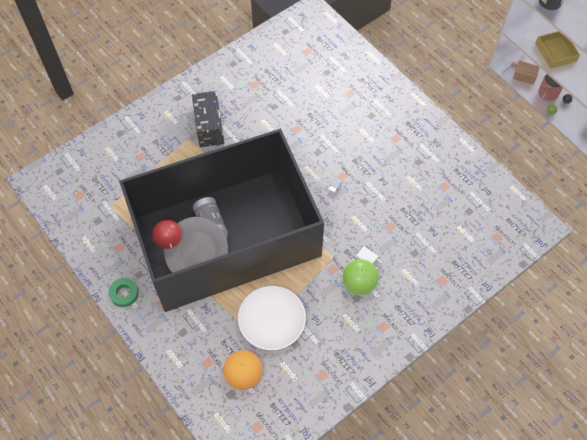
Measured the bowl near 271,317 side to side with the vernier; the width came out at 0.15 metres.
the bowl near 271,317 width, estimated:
0.15 metres
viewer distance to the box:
1.95 metres
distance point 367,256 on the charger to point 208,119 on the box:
0.53 metres
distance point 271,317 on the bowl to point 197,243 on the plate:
0.25 metres
